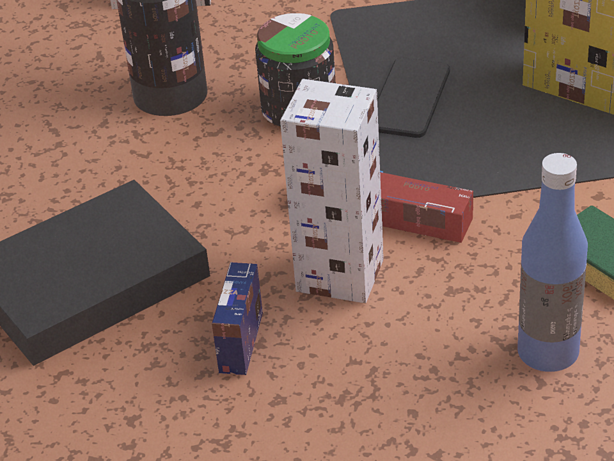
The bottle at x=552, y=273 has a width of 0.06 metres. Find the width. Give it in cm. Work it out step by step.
Real size ≈ 6.0 cm (given)
Answer: 6.0 cm
